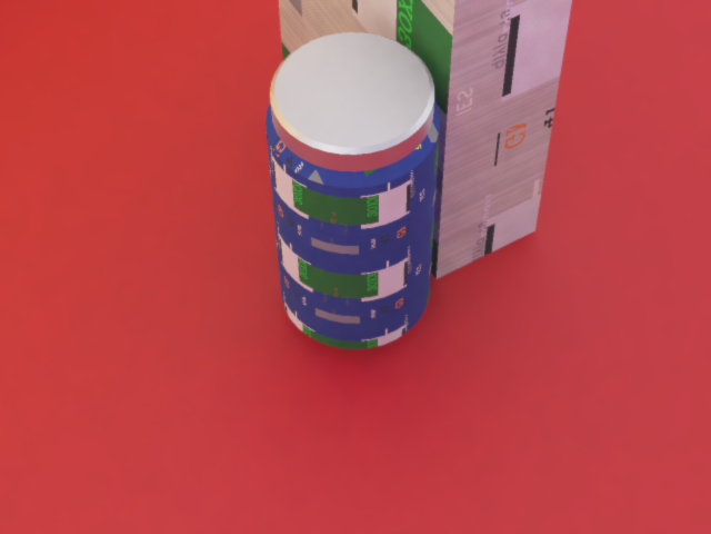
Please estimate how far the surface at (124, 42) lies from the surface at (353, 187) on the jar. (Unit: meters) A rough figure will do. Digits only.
0.29

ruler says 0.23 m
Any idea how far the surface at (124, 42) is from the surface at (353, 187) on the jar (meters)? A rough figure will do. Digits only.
0.23

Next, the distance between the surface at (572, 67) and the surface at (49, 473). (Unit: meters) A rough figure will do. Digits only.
0.3

